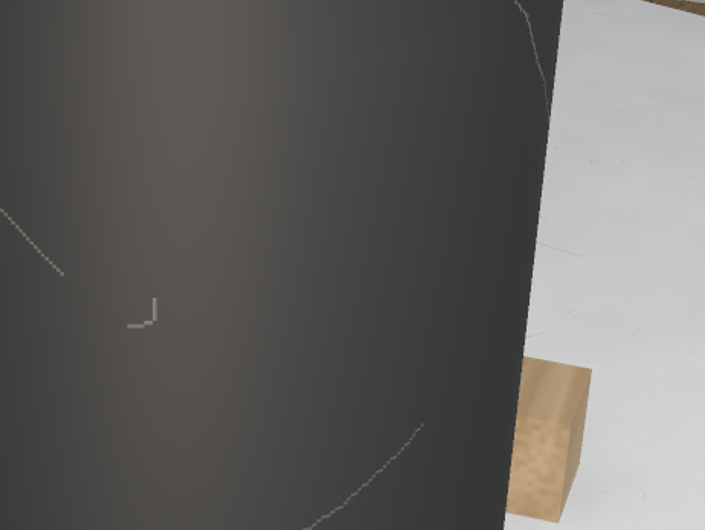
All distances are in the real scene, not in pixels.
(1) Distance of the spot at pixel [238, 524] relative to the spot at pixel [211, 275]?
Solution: 0.029 m
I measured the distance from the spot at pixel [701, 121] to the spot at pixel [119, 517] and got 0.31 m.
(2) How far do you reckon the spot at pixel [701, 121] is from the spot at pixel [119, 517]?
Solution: 0.31 m
